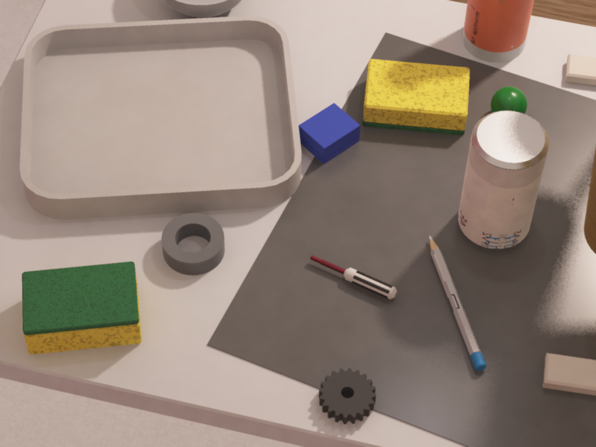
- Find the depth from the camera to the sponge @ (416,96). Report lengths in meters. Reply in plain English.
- I'd say 1.372 m.
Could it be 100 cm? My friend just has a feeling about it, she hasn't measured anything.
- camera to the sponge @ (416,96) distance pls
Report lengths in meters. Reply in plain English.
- It's 1.372 m away.
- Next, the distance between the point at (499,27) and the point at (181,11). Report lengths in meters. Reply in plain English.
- About 0.318 m, straight-line.
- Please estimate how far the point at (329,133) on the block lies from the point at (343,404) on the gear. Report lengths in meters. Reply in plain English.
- Somewhere around 0.287 m.
